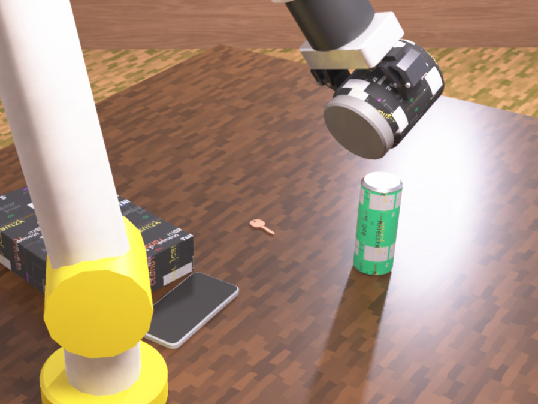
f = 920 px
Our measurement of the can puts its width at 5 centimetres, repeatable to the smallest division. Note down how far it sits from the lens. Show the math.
Physical size ~ 5.0 cm (given)
Endpoints: (357, 221), (397, 226)
Apparent size = sqrt((397 - 357)**2 + (226 - 221)**2) = 40 px
Distance from the camera = focal length * physical size / apparent size = 920 * 5.0 / 40 = 115.0 cm
